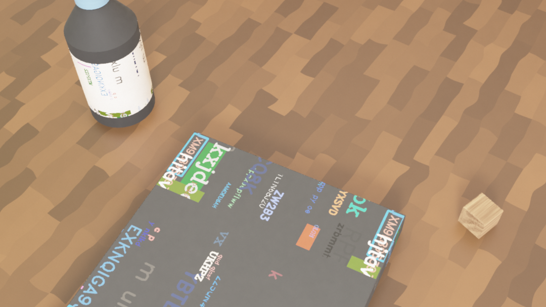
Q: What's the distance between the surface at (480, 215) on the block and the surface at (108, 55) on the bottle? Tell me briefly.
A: Approximately 346 millimetres.
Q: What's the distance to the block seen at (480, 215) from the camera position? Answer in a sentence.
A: It's 572 millimetres away.
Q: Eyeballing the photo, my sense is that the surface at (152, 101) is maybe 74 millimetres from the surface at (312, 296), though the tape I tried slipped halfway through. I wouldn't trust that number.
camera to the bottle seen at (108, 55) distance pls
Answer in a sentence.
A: The bottle seen at (108, 55) sits about 589 millimetres away.
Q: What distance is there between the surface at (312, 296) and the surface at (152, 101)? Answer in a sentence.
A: I'd say 266 millimetres.
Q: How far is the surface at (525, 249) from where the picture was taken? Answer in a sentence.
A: The depth is 579 millimetres.
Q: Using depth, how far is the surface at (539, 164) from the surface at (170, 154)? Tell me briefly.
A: Approximately 345 millimetres.
